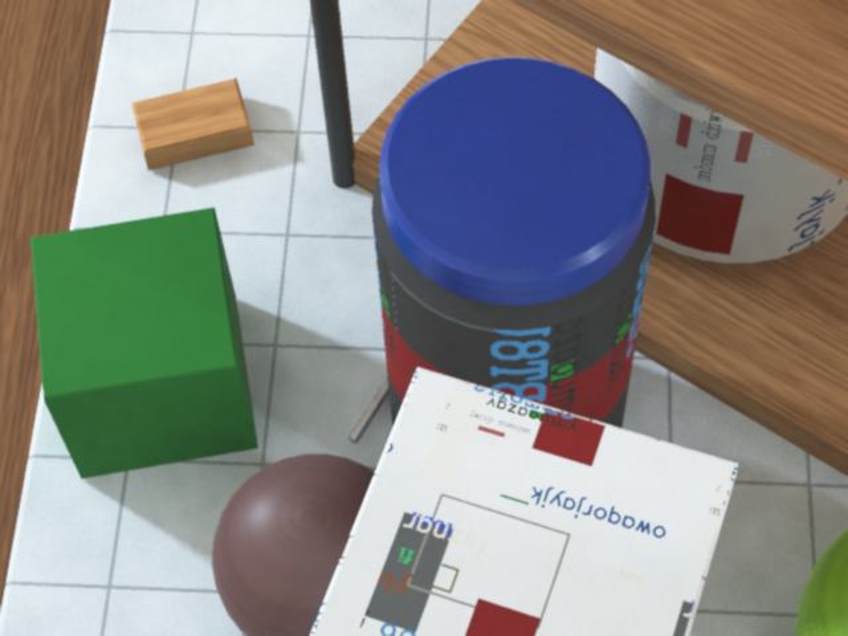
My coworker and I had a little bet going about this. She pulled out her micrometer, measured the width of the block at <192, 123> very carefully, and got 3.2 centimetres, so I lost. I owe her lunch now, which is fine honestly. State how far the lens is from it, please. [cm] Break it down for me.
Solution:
Actual size ≈ 3.2 cm (your figure)
Endpoints: (185, 91), (200, 156)
Size in the image = √((200 − 185)² + (156 − 91)²) = 67 px
Focal length ≈ 1750 px
Depth = focal length × actual size / size in the image = 1750 × 3.2 / 67 = 83.6 cm
